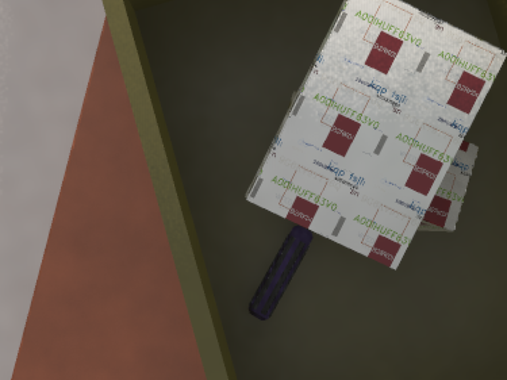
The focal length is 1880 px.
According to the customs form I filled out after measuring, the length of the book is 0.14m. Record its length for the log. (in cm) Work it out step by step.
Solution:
Actual span ≈ 14.0 cm (your figure)
No estimate is needed, so the answer is 14.0 cm.
